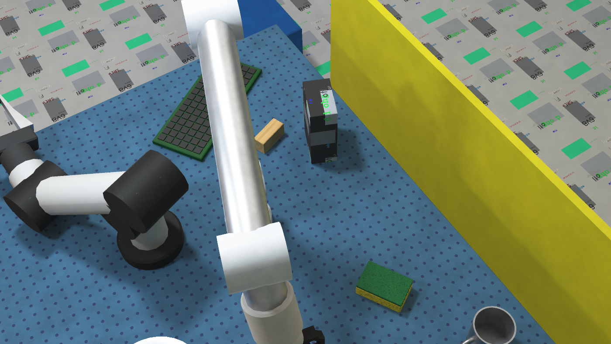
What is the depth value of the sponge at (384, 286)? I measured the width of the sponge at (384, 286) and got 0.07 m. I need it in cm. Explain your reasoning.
Actual size ≈ 7.0 cm, as given
Opposite edges: (376, 302), (391, 270)
Size in the image = √((391 - 376)² + (302 - 270)²) = 35 px
Focal length ≈ 710 px
Depth = focal length × actual size / size in the image = 710 × 7.0 / 35 = 142.0 cm
